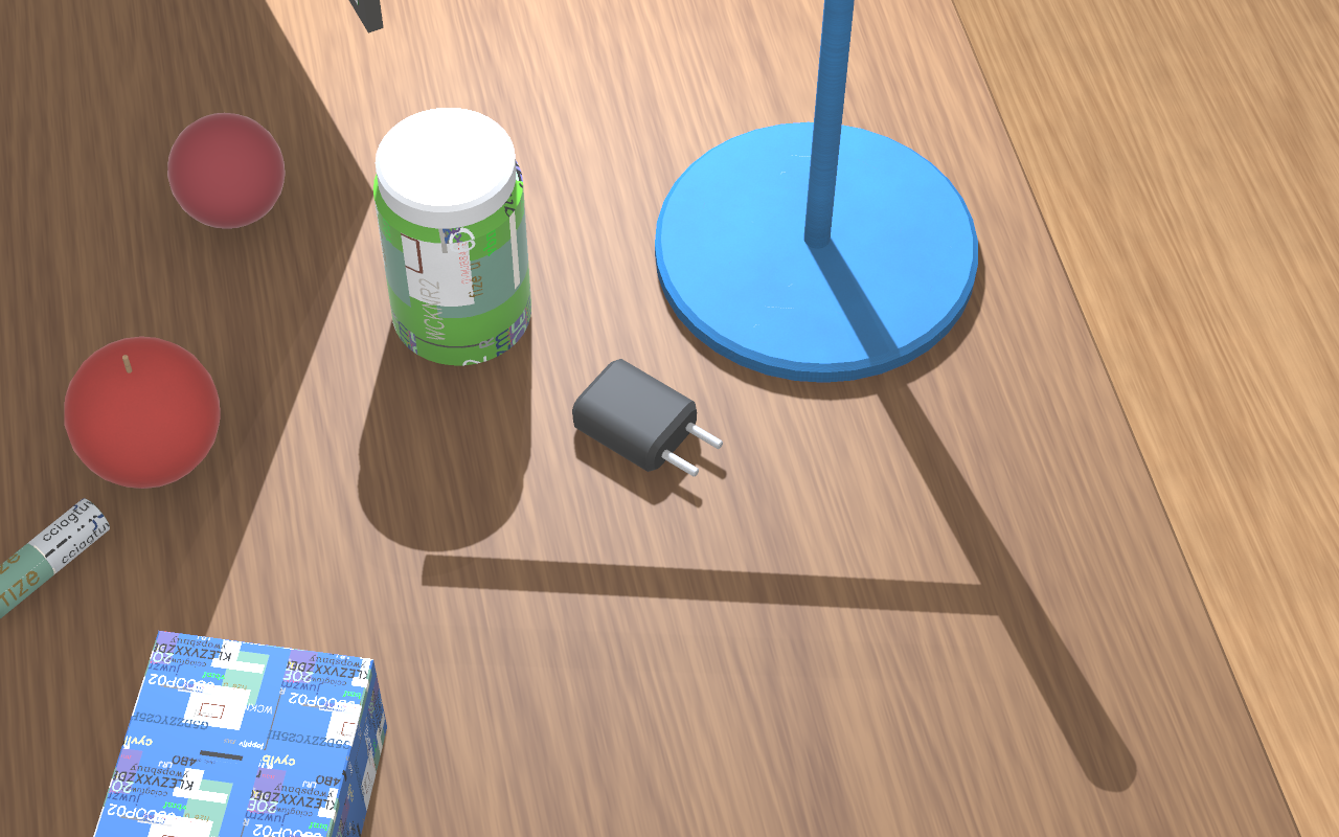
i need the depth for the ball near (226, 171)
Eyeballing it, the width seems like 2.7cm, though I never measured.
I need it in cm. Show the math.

Real span ≈ 5.5 cm
Opposite edges: (167, 171), (284, 171)
Span in pixels = 284 - 167 = 117 px
Focal length ≈ 2270 px
Distance = focal length · real span / span in pixels = 2270 · 5.5 / 117 = 106.7 cm
